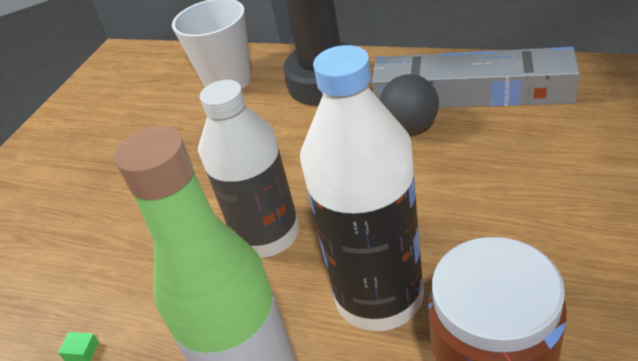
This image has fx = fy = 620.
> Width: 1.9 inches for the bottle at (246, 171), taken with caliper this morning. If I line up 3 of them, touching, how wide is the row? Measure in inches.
5.7 inches.
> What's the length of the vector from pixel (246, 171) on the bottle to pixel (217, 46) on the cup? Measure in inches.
About 8.4 inches.
